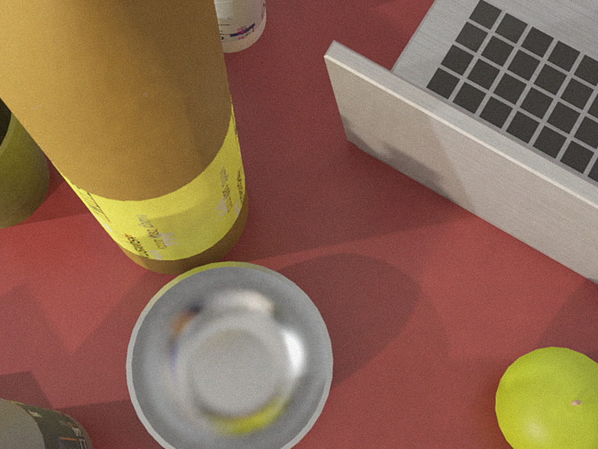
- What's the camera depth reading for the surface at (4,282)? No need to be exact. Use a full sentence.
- The surface at (4,282) sits 53 cm from the camera.
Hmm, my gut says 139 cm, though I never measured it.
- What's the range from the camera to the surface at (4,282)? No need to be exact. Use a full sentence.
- The surface at (4,282) sits 53 cm from the camera.
